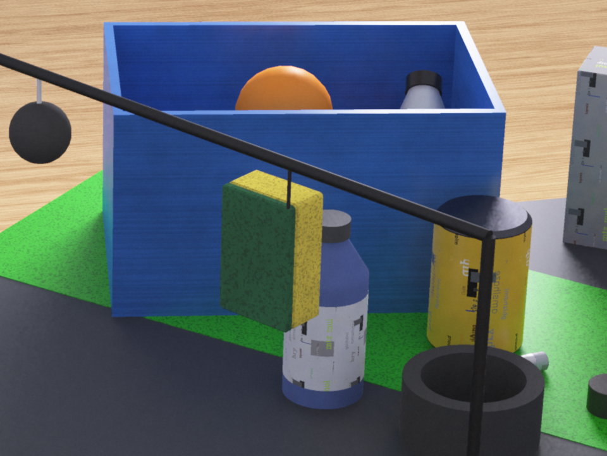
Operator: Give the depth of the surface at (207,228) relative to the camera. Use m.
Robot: Estimated at 2 m.
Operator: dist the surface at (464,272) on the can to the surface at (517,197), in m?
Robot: Close to 2.3 m.
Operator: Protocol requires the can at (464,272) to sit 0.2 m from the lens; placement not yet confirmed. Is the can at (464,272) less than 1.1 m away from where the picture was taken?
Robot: no
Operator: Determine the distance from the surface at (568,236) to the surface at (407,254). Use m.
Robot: They're about 0.2 m apart.
